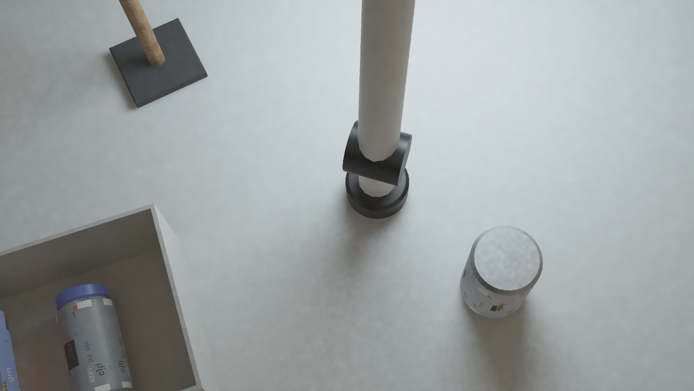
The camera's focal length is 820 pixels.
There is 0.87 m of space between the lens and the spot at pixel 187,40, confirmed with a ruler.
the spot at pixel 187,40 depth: 0.87 m
